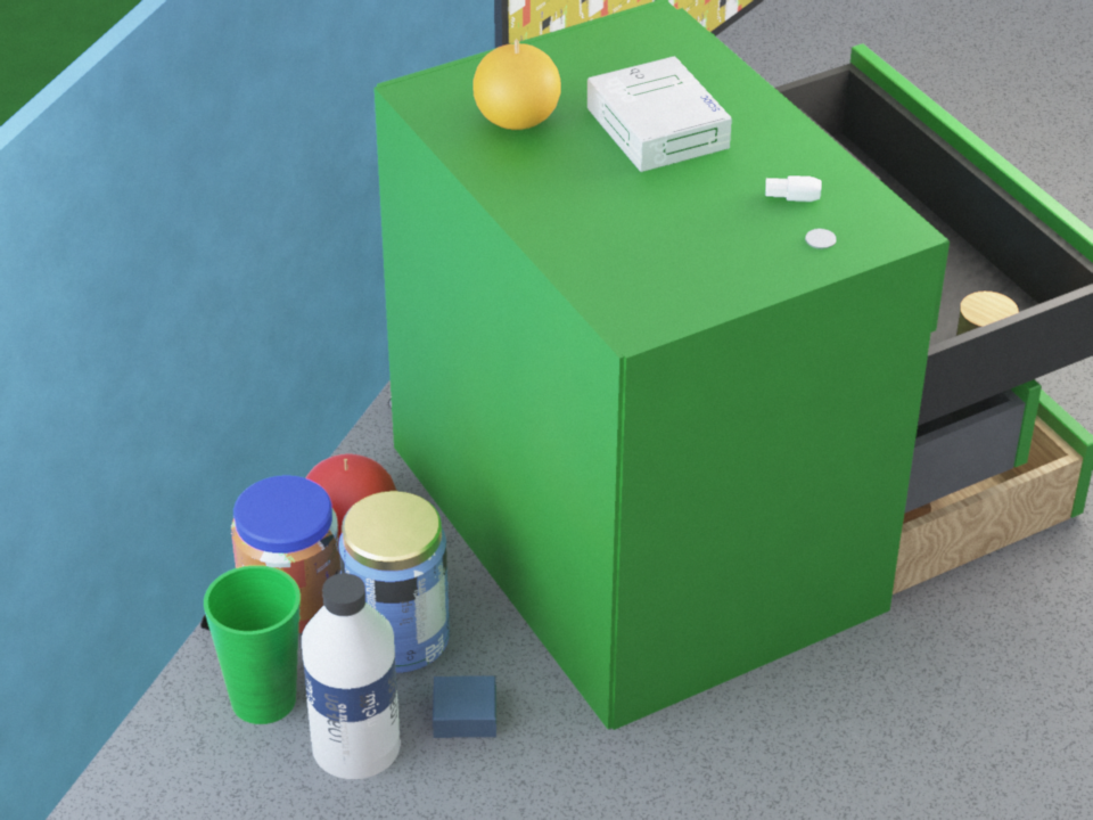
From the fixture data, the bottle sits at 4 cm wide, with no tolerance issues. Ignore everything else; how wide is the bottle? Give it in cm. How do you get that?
True size ≈ 4.0 cm (from the question)
There's nothing to calculate: the width is 4.0 cm.
